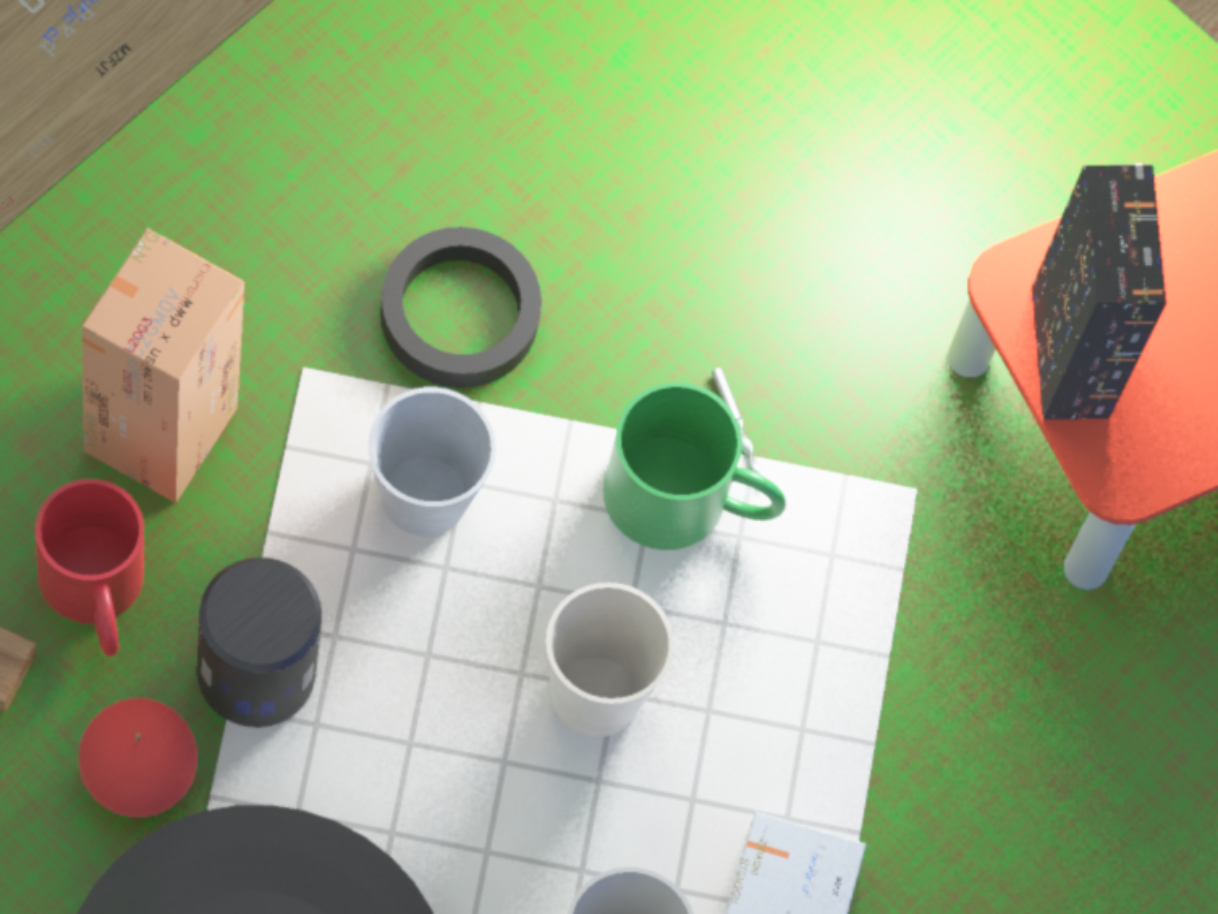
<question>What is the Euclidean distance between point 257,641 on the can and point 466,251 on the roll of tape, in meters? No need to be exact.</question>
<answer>~0.3 meters.</answer>
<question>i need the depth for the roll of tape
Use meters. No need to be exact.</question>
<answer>~3.1 meters.</answer>
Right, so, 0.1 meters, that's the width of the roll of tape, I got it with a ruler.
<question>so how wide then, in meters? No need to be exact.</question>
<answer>0.1 meters.</answer>
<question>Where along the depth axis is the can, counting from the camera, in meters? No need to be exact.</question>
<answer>~2.9 meters.</answer>
